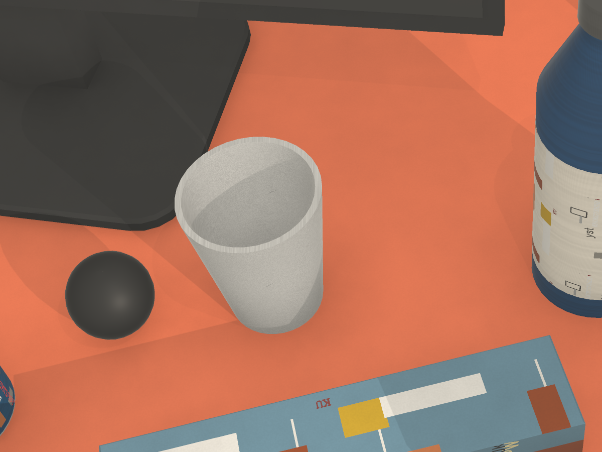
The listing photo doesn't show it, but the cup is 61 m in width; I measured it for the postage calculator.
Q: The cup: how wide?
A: It looks closer to 61 mm, so I'd double-check that 61 m.
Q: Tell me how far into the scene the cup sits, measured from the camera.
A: 539 mm.
